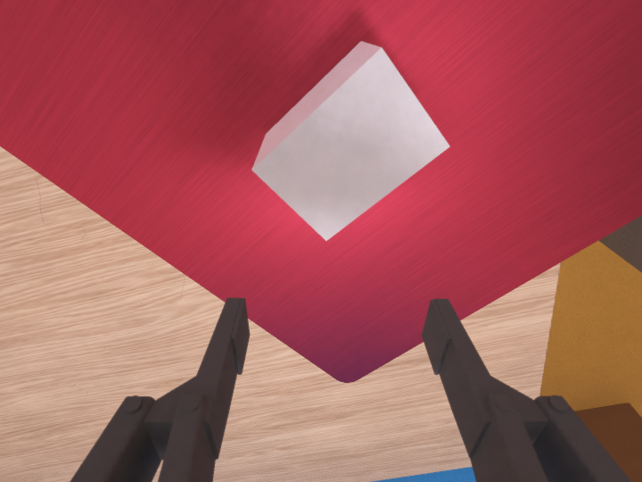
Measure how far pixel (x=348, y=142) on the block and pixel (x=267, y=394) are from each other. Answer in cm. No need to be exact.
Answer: 29 cm
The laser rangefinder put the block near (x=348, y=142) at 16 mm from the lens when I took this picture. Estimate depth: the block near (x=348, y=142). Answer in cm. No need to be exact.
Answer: That 16 mm doesn't fit this picture. I'd estimate 16 cm.
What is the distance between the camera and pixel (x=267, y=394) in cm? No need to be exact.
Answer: 36 cm
